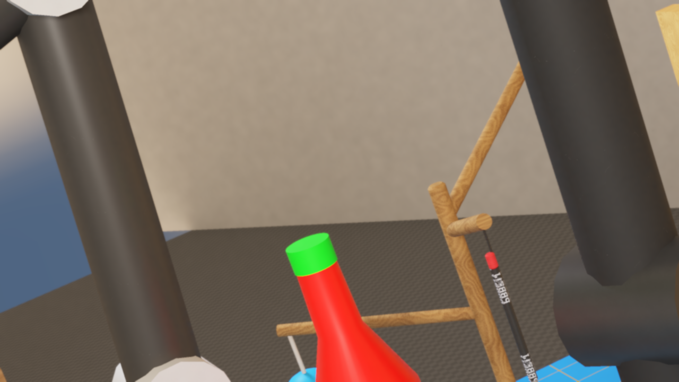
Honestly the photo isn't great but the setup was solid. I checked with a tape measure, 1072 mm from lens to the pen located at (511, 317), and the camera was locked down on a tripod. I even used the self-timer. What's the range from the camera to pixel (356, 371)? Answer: 924 mm.
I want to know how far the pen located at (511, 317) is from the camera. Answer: 1072 mm.
